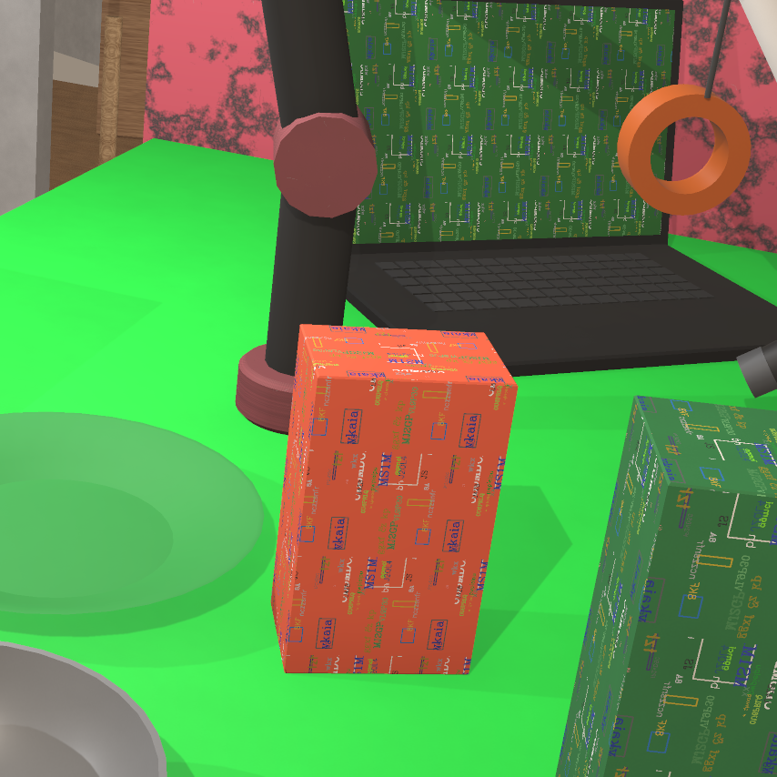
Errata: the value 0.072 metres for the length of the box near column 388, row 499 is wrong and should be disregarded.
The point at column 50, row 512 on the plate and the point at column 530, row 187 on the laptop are 0.641 metres apart.
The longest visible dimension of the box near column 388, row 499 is 0.163 metres.
